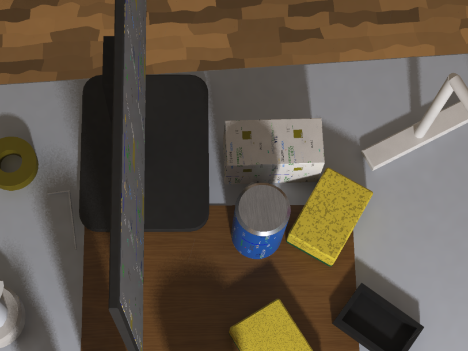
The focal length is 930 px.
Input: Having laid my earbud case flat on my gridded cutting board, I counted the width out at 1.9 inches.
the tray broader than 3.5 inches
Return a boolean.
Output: False
